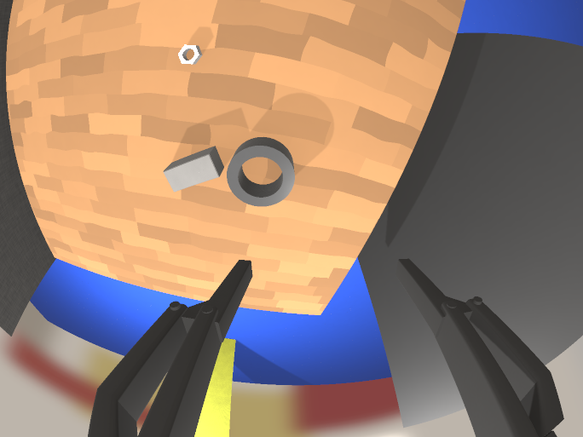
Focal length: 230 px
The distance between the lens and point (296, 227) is 50.7 centimeters.
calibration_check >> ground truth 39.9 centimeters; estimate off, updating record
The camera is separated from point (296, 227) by 39.9 centimeters.
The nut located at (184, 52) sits 21.6 centimeters from the camera.
